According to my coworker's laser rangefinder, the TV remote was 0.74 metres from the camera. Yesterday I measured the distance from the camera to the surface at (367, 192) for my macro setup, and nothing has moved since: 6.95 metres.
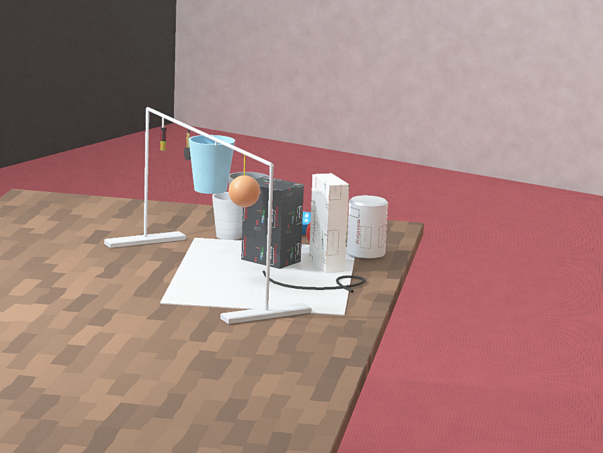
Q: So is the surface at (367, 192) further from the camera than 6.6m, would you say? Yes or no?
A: yes
